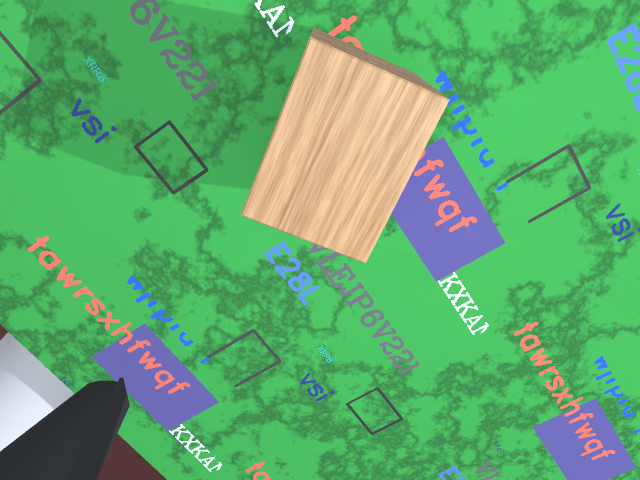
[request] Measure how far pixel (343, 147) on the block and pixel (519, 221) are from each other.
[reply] 12.9 cm.
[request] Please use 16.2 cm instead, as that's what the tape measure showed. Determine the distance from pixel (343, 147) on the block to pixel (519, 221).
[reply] 16.2 cm.
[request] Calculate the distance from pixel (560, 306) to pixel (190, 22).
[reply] 29.7 cm.
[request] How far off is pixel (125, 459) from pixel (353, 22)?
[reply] 187.3 cm.
